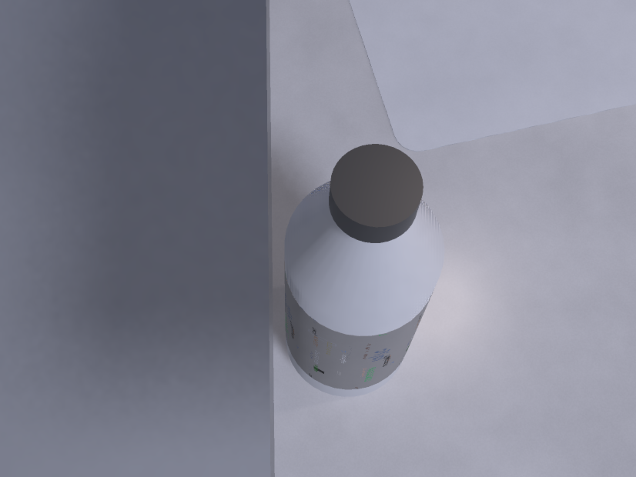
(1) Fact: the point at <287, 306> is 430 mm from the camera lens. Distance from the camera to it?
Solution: 430 mm
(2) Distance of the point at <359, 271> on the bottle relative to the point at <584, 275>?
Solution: 225 mm
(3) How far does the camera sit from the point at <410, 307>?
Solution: 375 mm
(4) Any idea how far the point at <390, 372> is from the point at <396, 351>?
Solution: 48 mm
